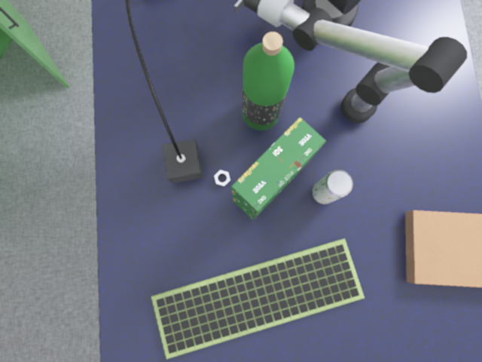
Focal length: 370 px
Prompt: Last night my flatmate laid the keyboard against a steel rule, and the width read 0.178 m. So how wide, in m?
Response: 0.178 m

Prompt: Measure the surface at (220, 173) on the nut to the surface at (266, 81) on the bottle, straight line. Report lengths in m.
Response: Roughly 0.376 m

